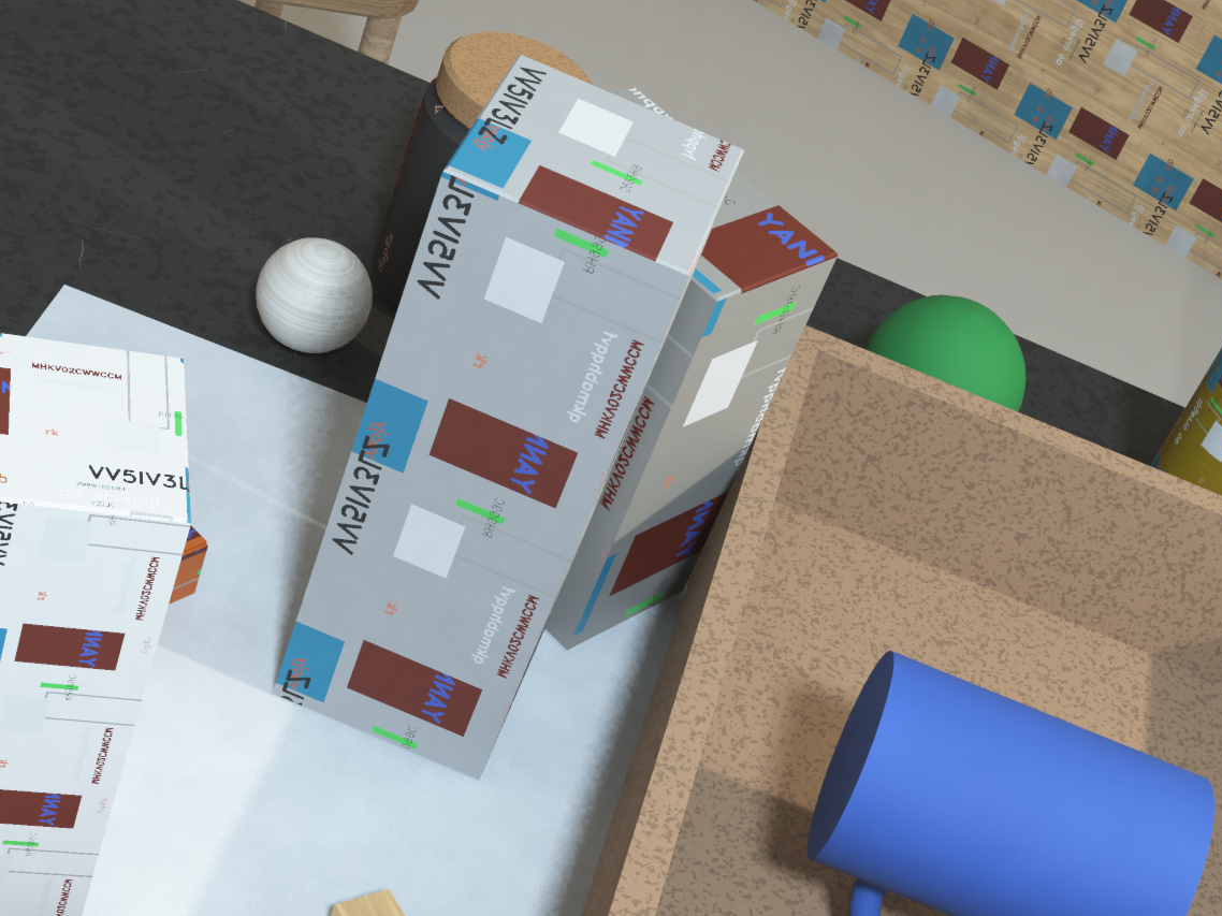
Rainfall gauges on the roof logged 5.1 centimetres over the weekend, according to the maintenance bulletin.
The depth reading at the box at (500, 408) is 68.2 centimetres.
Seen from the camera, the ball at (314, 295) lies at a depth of 87.2 centimetres.
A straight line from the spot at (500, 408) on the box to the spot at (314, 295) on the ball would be 21.2 centimetres long.
